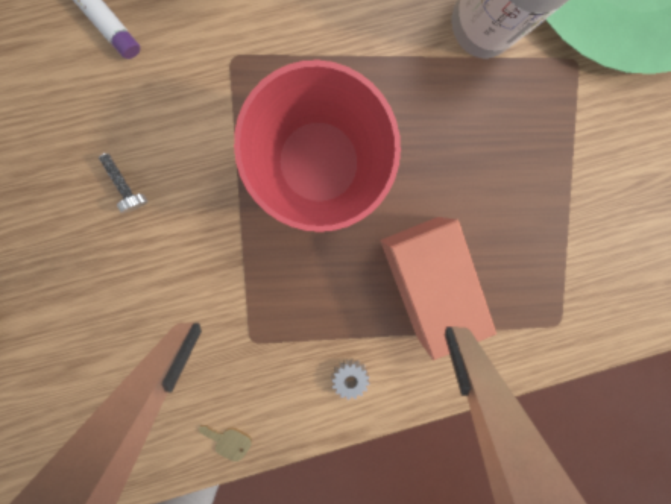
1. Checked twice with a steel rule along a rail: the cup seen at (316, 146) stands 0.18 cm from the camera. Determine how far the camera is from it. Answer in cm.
0.18 cm can't be right. It looks like about 27.9 cm.
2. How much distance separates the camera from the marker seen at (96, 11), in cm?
25.3 cm.
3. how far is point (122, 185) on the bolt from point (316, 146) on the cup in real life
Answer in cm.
13.9 cm.
